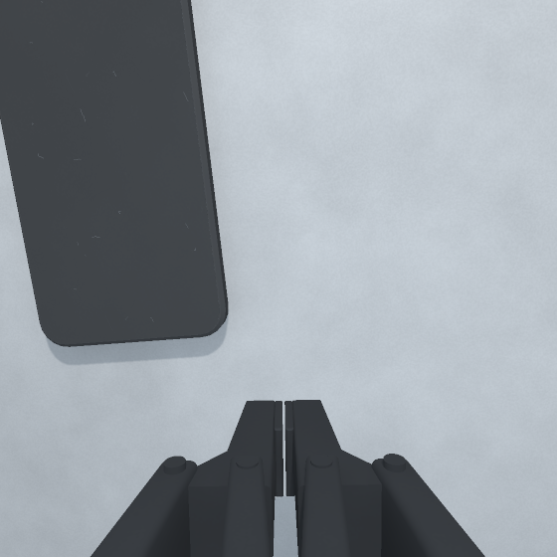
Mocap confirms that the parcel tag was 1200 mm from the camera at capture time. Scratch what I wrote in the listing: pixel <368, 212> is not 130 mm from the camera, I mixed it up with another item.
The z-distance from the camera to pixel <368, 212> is 150 mm.
